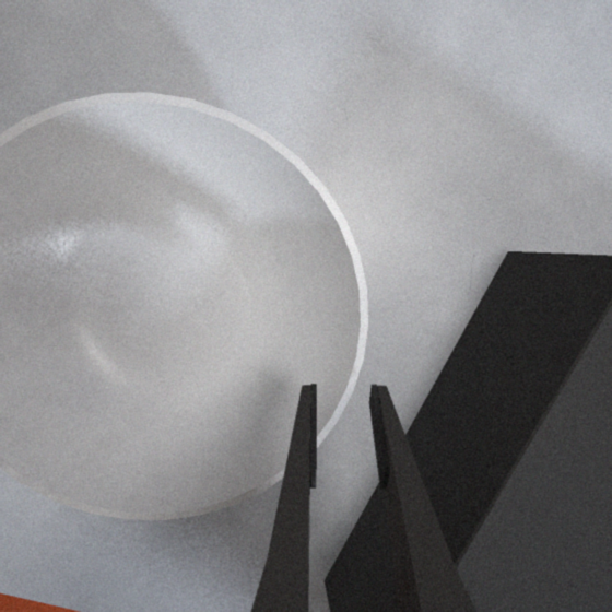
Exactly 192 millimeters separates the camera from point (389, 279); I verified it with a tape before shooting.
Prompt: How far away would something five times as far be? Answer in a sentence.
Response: It works out to 960 millimeters.

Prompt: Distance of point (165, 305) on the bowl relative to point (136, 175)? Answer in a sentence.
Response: I get 55 millimeters.

